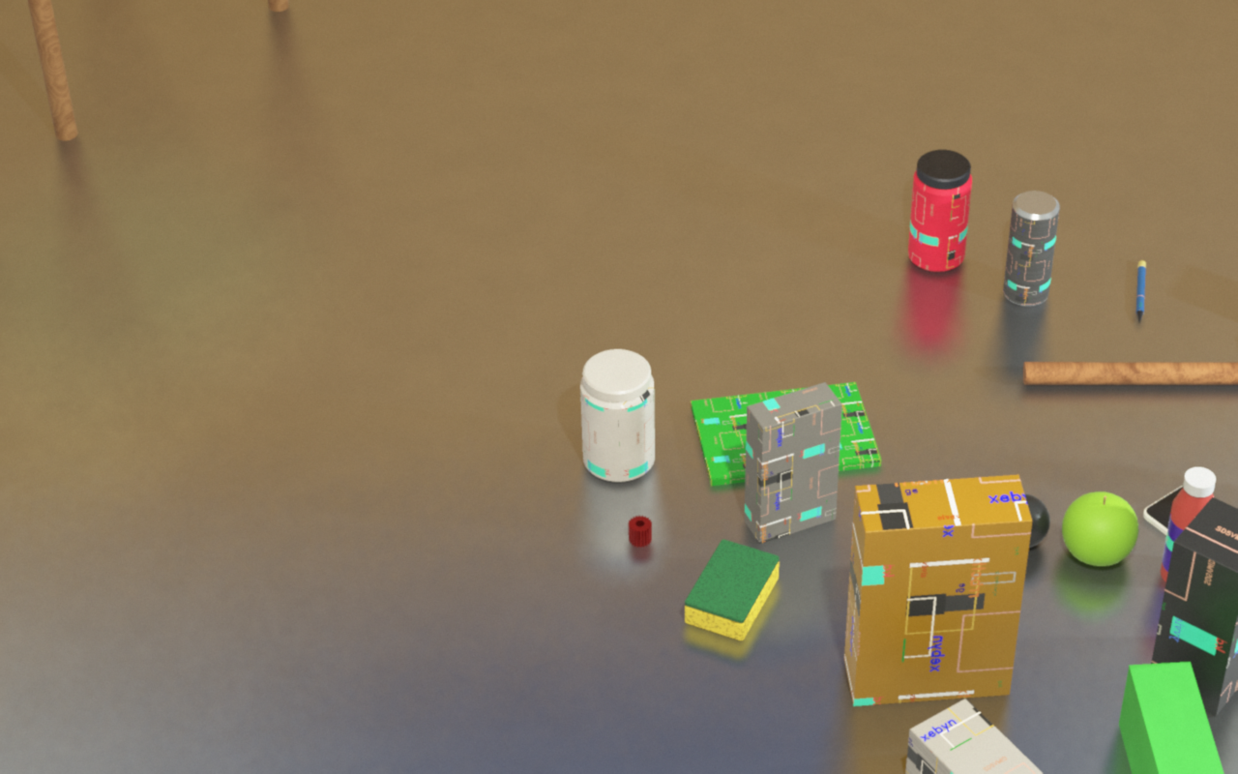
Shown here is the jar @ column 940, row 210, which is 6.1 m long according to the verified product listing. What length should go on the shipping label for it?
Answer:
It looks closer to 0.15 m, so I'd double-check that 6.1 m.
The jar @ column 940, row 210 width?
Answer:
My estimate is 0.07 m.
